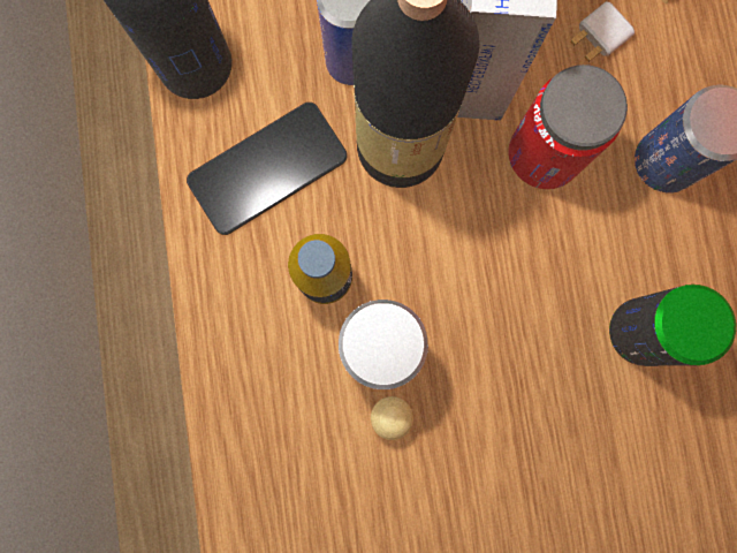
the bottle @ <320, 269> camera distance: 598mm
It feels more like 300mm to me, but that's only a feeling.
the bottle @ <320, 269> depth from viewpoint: 598mm
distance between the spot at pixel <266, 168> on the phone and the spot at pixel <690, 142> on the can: 386mm
